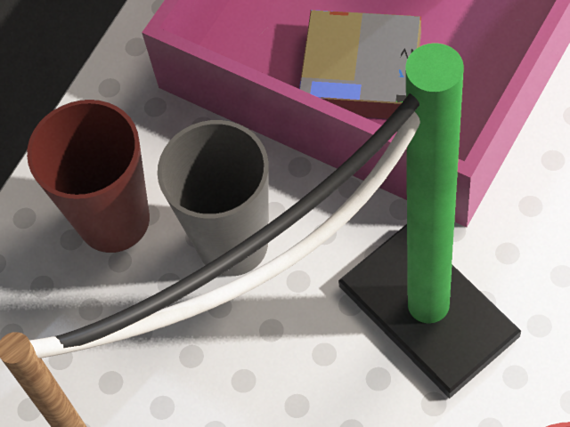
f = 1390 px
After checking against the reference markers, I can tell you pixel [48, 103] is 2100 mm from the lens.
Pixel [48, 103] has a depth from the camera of 2100 mm.
